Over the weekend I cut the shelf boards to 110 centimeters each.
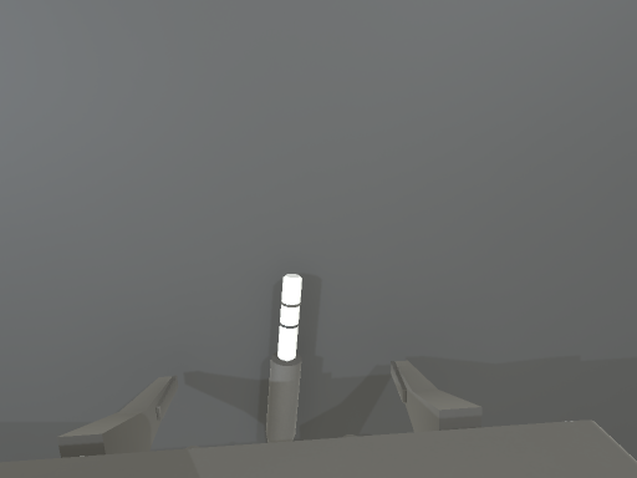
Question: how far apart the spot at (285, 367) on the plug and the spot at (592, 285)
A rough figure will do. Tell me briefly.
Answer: Close to 11 centimeters.

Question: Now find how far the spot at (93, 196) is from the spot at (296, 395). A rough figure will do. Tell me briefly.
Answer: Roughly 9 centimeters in a straight line.

